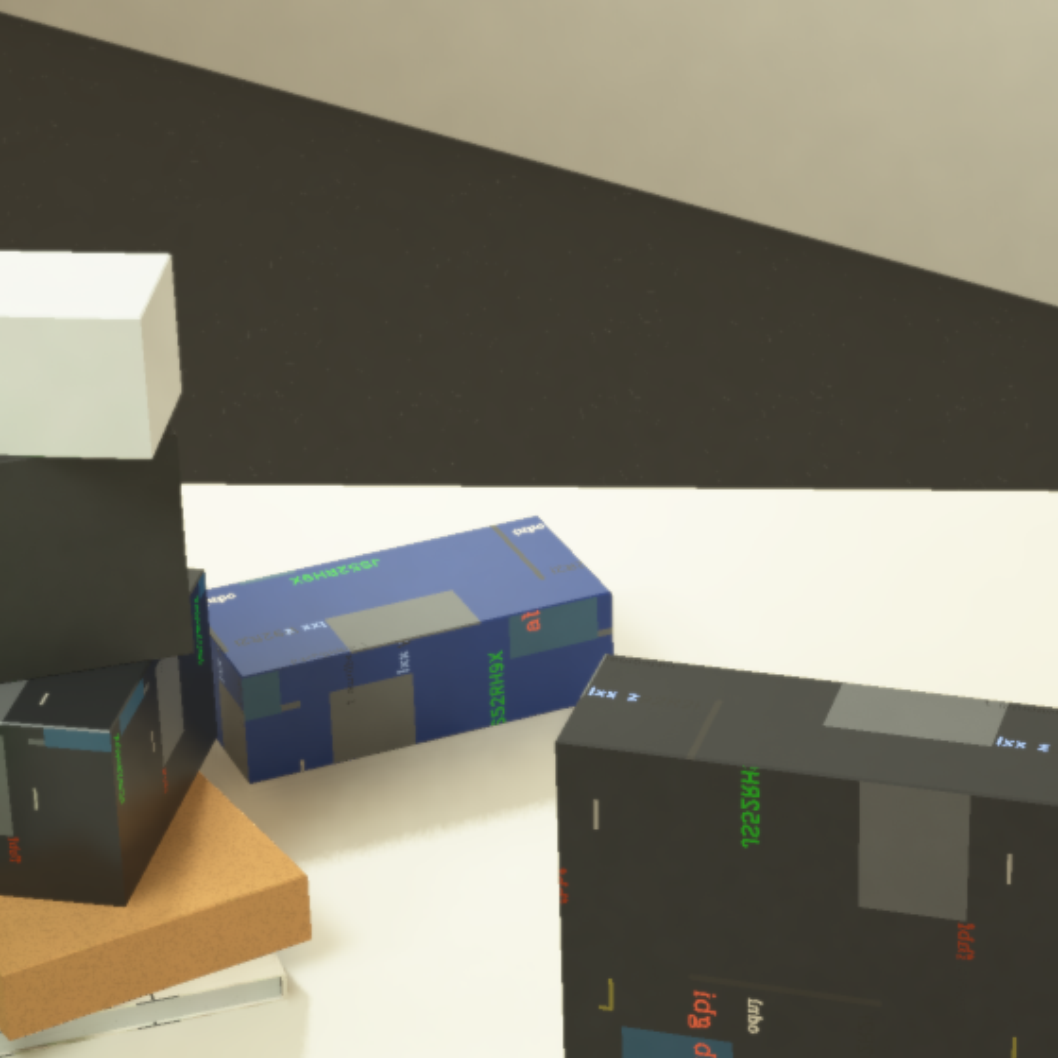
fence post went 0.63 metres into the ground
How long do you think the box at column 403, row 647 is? about 0.18 metres
